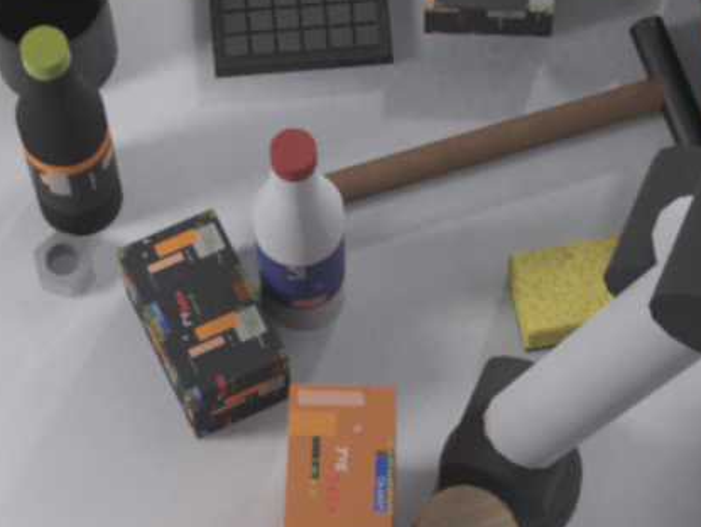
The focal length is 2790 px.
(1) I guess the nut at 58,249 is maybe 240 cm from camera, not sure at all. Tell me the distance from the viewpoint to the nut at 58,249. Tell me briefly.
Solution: The nut at 58,249 has a depth from the camera of 197 cm.
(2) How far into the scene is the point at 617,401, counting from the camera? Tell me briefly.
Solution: The distance from the camera to the point at 617,401 is 161 cm.
